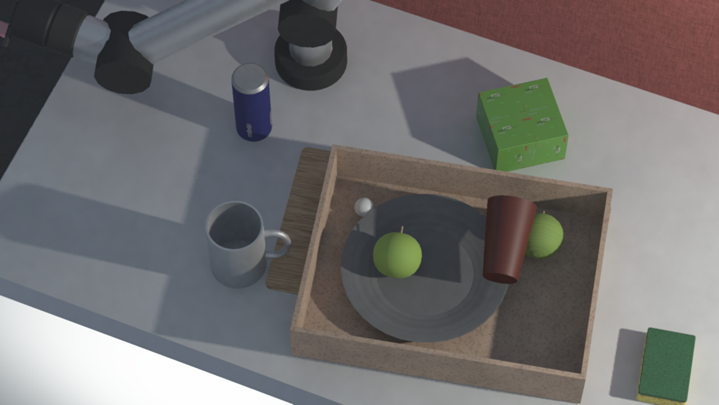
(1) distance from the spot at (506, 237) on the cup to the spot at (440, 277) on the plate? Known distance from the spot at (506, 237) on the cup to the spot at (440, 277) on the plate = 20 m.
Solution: Roughly 0.13 m. The 20 m figure must have the wrong number or unit.
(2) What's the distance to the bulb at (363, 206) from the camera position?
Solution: 2.86 m
